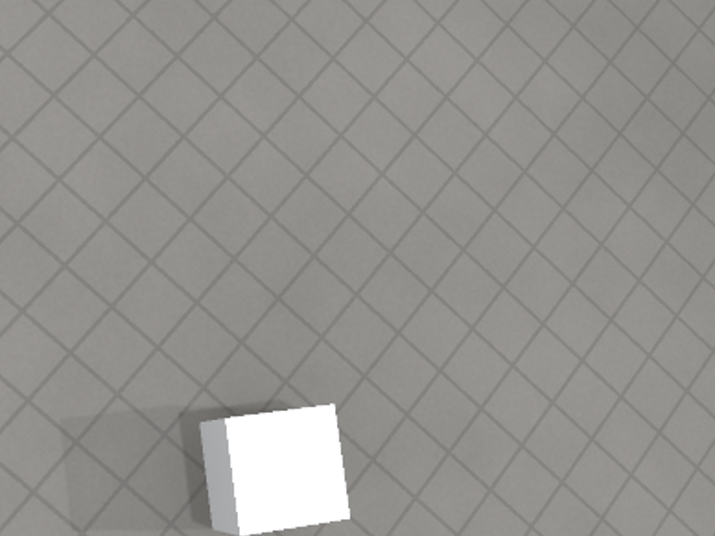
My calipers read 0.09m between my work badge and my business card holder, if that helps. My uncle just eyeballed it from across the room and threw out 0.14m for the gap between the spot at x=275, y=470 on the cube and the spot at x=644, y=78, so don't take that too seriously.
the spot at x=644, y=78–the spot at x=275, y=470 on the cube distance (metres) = 0.122
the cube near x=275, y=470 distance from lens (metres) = 0.178
